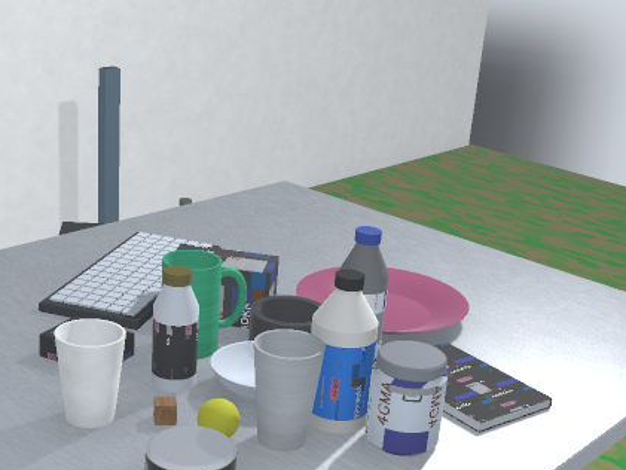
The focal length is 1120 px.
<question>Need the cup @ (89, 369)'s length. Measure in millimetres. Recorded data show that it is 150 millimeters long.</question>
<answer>150 millimeters</answer>
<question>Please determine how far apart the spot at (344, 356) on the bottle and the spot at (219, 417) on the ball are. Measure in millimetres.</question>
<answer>roughly 189 millimeters</answer>
